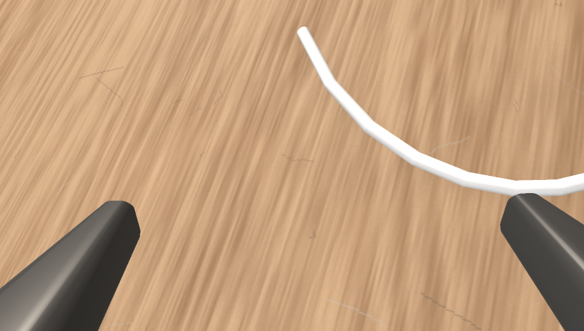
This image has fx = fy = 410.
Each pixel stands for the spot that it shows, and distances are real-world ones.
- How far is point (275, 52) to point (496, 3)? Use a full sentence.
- Measured in 3D, the distance from point (275, 52) to point (496, 3) is 7.8 cm.
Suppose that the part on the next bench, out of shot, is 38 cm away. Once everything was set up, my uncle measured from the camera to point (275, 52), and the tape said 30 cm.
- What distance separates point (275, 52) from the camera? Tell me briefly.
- The distance from the camera to point (275, 52) is 30 cm.
